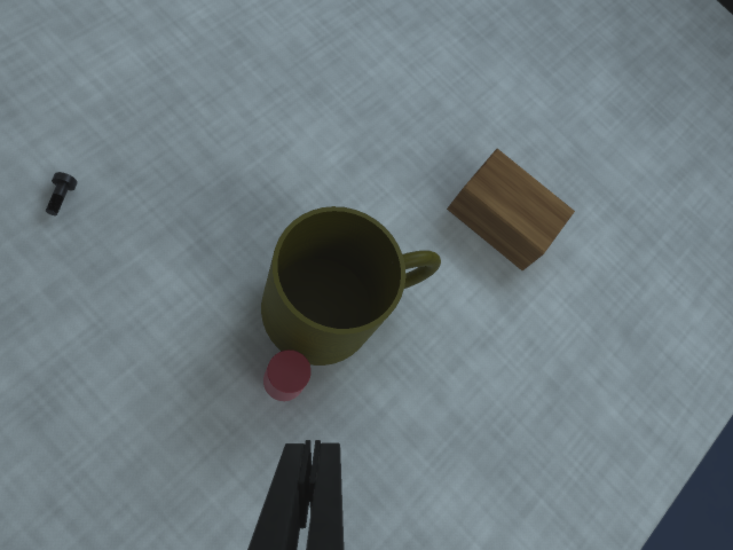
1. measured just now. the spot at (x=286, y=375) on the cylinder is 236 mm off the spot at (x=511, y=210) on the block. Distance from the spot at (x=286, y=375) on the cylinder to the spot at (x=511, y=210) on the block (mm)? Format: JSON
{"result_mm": 236}
